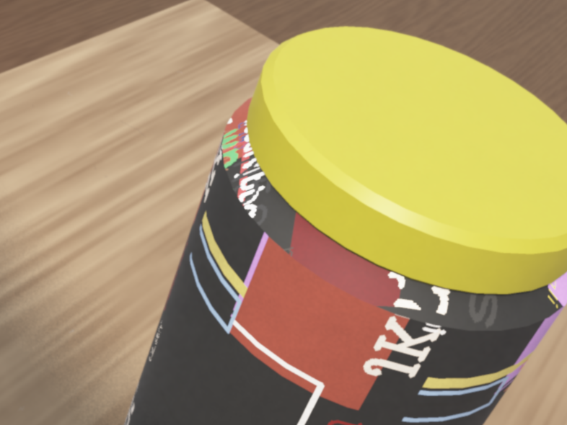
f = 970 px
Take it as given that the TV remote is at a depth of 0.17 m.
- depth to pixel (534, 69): 2.412 m
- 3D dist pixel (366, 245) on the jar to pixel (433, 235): 0.013 m
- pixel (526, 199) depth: 0.199 m
